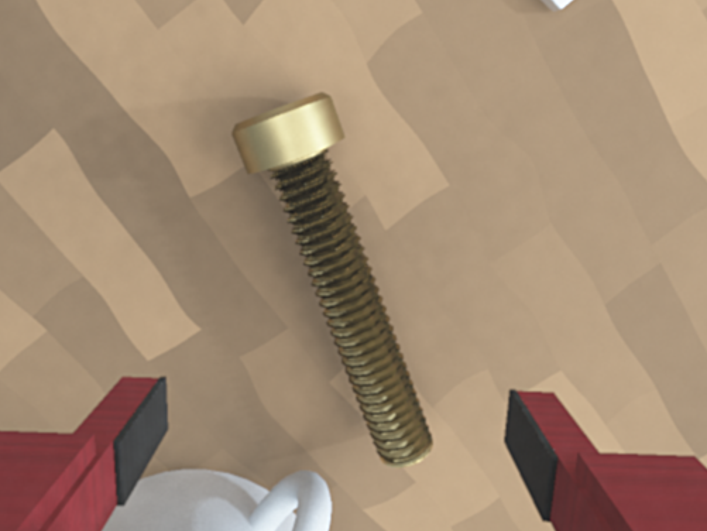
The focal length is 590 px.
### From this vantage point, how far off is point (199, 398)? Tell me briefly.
That's 21.1 cm.

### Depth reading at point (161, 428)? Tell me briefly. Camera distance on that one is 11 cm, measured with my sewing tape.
The stated value is 11 cm.

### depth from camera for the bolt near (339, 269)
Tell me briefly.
17.4 cm from the camera.

